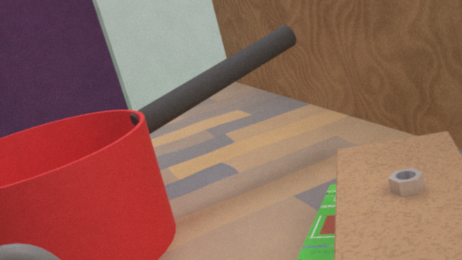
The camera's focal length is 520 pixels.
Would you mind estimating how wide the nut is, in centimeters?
1.8 centimeters.
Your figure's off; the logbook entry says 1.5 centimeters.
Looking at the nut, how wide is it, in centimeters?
1.5 centimeters.
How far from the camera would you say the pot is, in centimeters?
27.9 centimeters.
